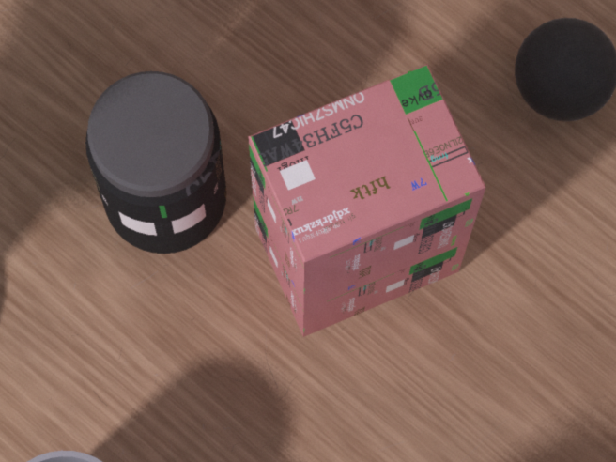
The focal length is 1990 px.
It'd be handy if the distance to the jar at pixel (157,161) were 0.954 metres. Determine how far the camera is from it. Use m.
0.978 metres
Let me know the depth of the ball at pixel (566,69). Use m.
1.061 metres
